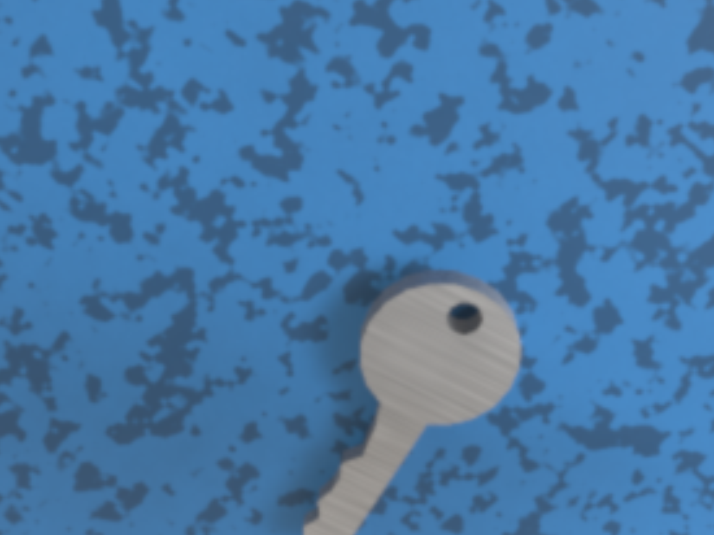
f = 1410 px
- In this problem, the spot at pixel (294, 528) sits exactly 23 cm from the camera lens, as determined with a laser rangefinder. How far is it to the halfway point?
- 11.5 cm.
